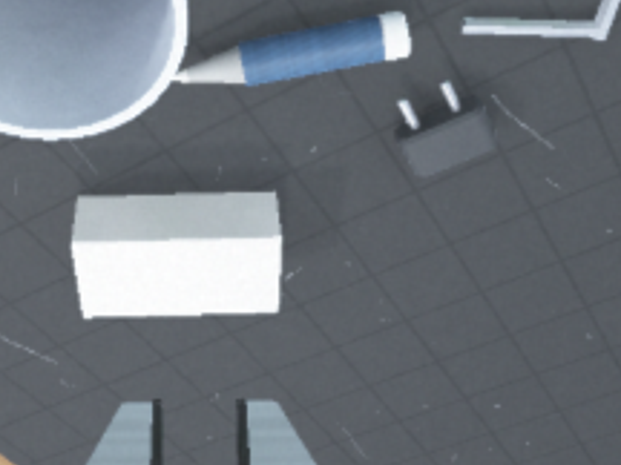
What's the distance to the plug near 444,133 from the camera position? 0.396m
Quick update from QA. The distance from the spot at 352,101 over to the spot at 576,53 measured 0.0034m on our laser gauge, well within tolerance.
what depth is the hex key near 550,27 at 0.374m
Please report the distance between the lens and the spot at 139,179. 0.415m
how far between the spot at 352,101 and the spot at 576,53 0.0034m can't be right. It looks like about 0.096m.
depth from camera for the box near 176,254 0.407m
